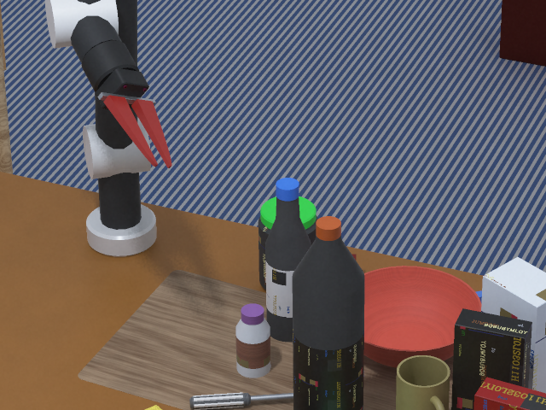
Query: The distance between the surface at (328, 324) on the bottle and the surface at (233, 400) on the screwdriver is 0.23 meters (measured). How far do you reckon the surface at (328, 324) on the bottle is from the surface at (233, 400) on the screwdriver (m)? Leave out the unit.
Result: 0.23
